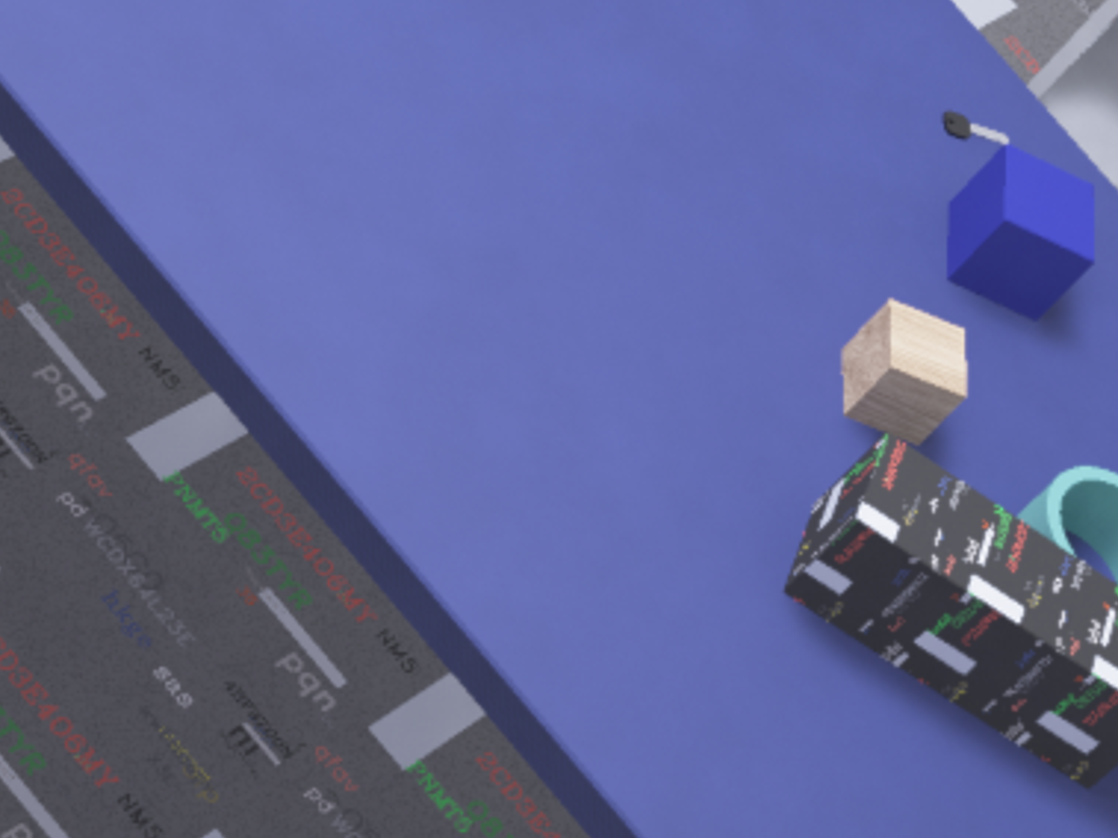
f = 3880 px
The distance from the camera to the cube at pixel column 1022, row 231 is 2.2 m.
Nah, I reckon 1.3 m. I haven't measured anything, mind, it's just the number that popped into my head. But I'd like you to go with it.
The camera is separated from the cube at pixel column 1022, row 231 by 2.2 m.
